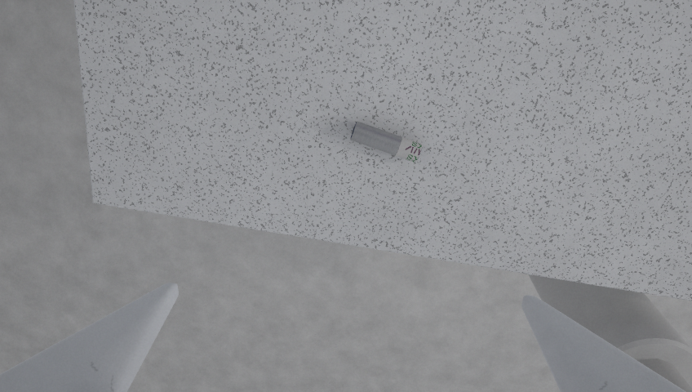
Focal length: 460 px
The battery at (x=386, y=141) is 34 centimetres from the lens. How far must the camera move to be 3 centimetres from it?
31 centimetres
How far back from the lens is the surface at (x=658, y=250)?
~37.7 centimetres
